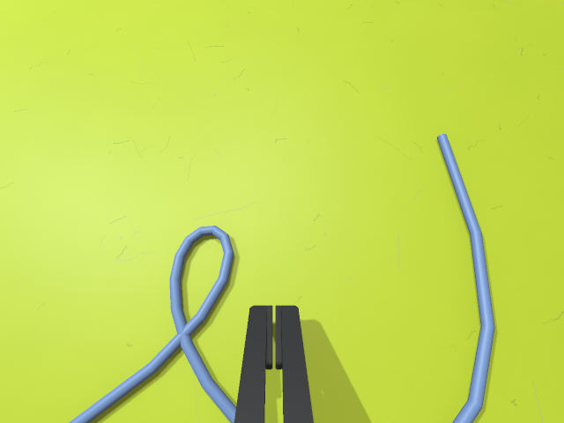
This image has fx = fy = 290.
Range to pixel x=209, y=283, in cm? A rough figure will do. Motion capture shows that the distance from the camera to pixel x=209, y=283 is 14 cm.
14 cm

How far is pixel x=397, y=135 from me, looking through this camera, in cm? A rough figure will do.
Approximately 17 cm

